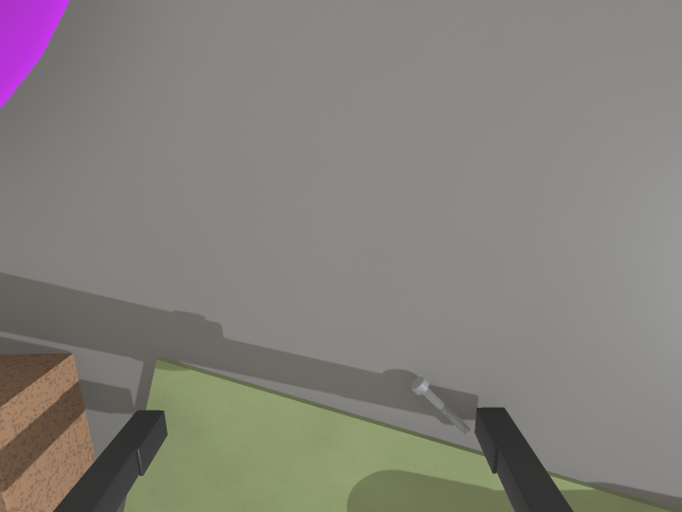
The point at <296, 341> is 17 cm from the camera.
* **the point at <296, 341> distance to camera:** 17 cm.
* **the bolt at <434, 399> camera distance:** 16.9 cm.
